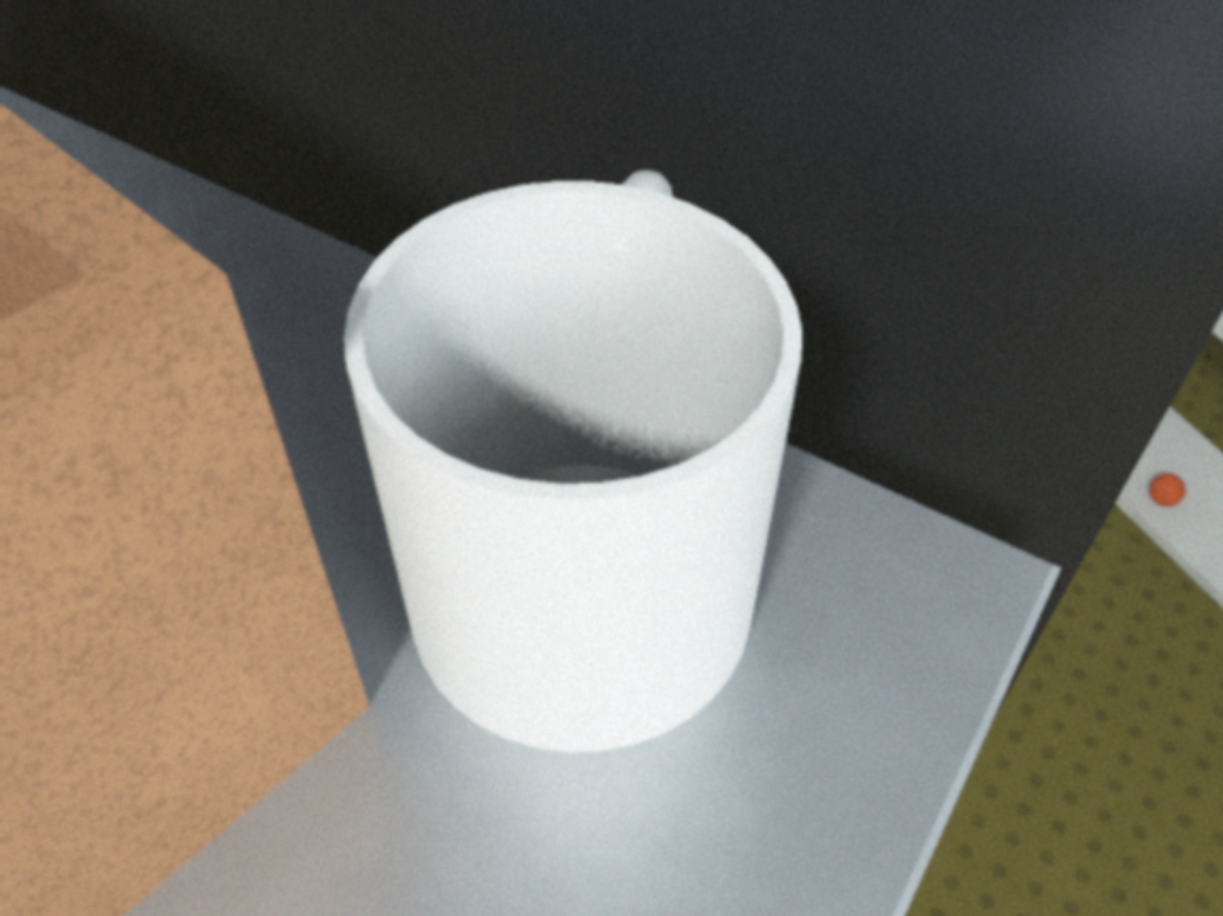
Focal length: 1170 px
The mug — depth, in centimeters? 26.6
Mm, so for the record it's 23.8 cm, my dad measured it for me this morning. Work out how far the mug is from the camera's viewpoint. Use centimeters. 23.8
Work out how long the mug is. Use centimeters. 10.1
